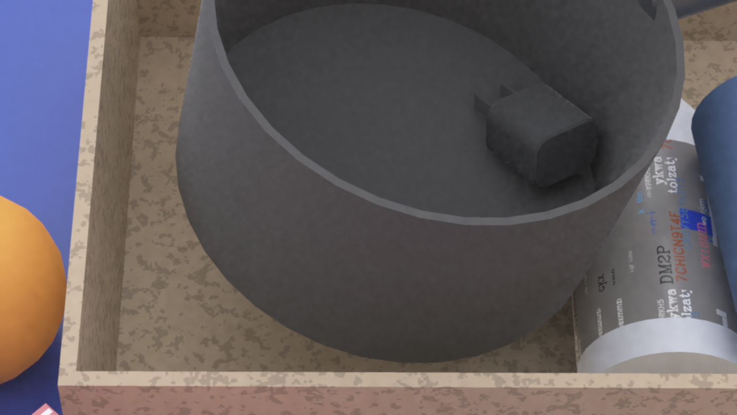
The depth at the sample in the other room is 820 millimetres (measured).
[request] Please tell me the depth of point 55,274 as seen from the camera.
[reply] approx. 841 millimetres
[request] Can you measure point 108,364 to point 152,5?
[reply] approx. 188 millimetres
